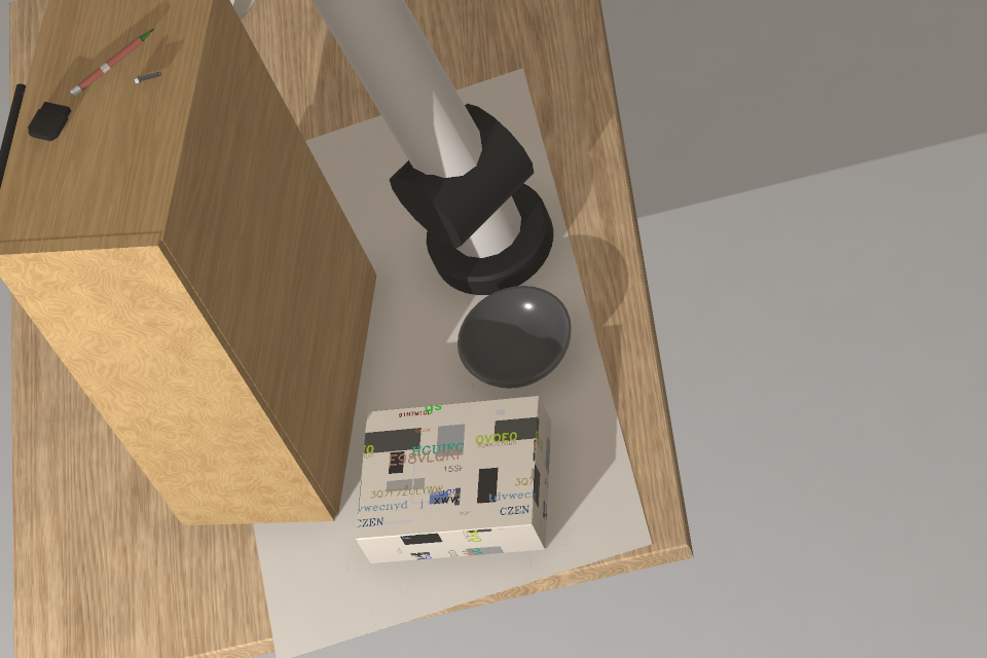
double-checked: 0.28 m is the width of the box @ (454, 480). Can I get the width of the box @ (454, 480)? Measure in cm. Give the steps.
True size ≈ 28.0 cm (as stated)
So the width is 28.0 cm.
